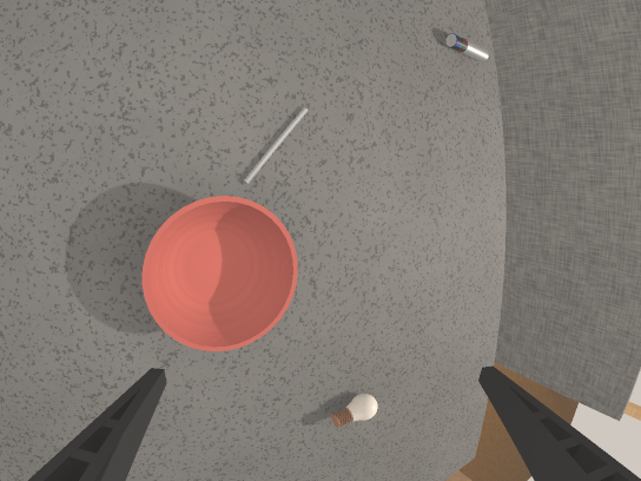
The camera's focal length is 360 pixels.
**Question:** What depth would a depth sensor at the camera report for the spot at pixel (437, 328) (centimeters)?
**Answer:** 34.1 cm

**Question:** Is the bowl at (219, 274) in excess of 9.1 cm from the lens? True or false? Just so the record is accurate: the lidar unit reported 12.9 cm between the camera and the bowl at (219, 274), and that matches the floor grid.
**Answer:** True

